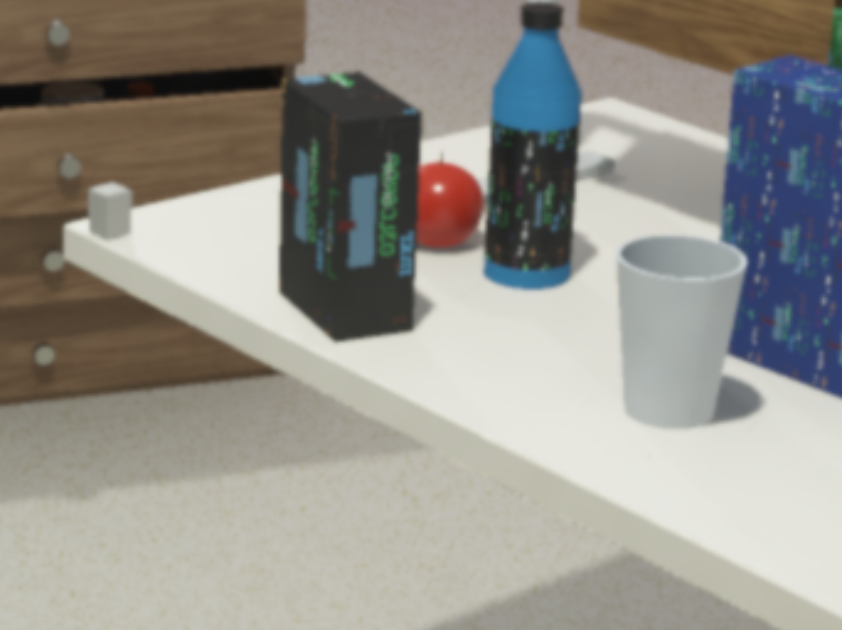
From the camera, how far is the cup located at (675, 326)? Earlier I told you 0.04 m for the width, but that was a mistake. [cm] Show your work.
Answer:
Actual size ≈ 6.8 cm
Endpoints: (621, 332), (729, 332)
Size in pixels = 729 - 621 = 108 px
Focal length ≈ 2650 px
Distance from the camera = focal length * actual size / size in pixels = 2650 * 6.8 / 108 = 166.9 cm
